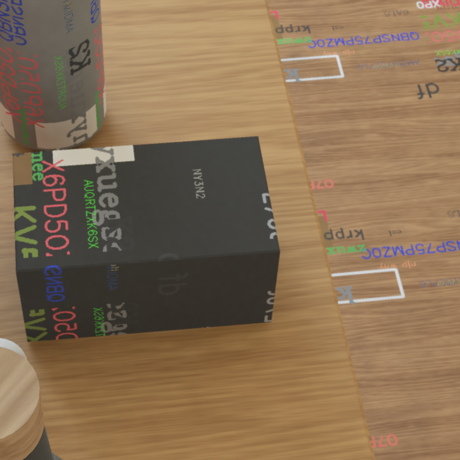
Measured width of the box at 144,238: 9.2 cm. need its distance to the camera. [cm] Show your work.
Actual size = 9.2 cm (as stated)
Opposite edges: (15, 248), (275, 229)
Apparent size = sqrt((275 - 15)^2 + (248 - 229)^2) = 261 px
Focal length ≈ 1230 px
Depth = focal length * actual size / apparent size = 1230 * 9.2 / 261 = 43.4 cm
